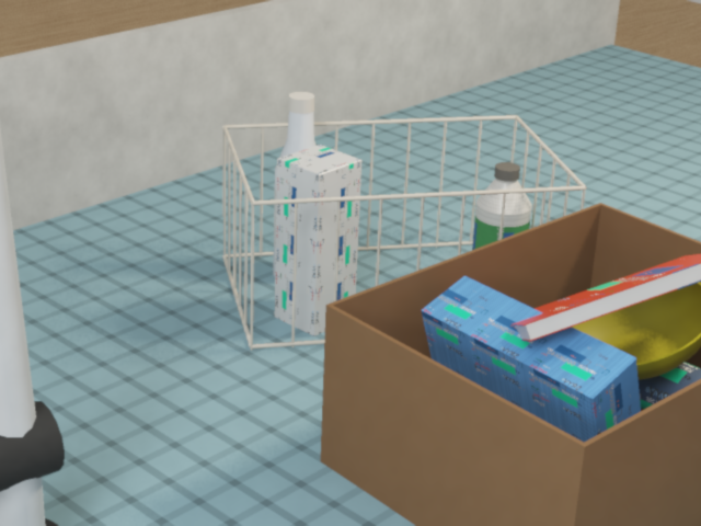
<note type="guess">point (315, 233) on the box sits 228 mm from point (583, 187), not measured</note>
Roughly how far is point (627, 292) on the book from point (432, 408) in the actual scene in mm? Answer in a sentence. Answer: I'd say 205 mm.
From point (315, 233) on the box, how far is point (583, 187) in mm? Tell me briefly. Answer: 301 mm
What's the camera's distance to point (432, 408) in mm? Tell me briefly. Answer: Roughly 1143 mm from the viewpoint.
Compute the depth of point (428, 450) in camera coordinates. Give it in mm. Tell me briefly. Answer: Approximately 1162 mm.
